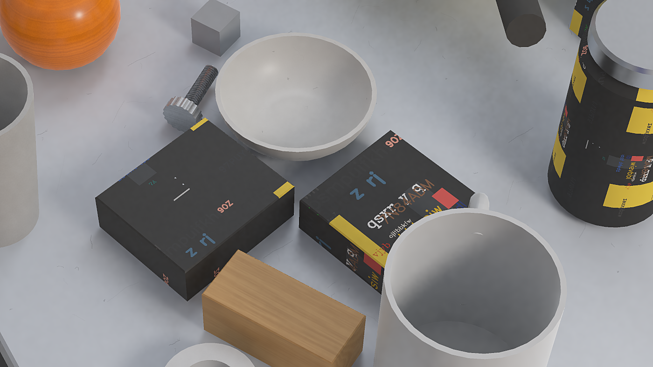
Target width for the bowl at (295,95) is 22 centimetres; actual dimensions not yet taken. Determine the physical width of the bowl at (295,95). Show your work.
Depth ≈ 84.1 cm
Edge pixels: (215, 96), (376, 96)
Size in pixels = 376 - 215 = 161 px
Focal length ≈ 1370 px
Real size = depth * size in pixels / focal length = 84.1 * 161 / 1370 = 9.9 cm
